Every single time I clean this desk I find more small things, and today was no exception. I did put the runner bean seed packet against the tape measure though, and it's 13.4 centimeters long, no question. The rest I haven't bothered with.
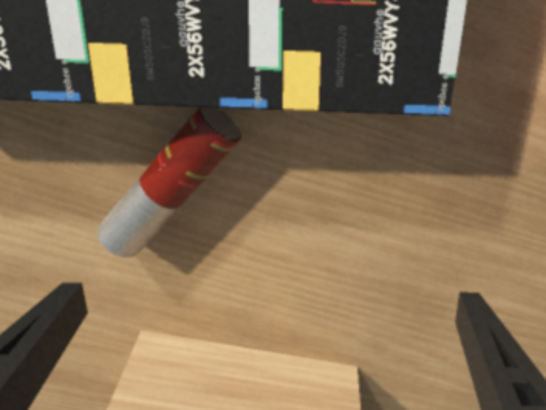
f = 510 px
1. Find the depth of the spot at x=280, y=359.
Around 24.1 centimeters.
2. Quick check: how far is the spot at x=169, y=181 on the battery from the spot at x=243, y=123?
Around 3.4 centimeters.
